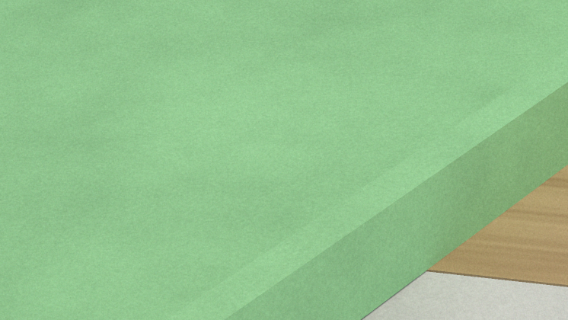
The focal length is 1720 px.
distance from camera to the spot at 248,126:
34.9 centimetres
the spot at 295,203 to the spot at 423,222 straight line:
3.2 centimetres
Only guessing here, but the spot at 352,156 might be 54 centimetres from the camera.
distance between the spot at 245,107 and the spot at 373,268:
7.7 centimetres
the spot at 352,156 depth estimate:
33.4 centimetres
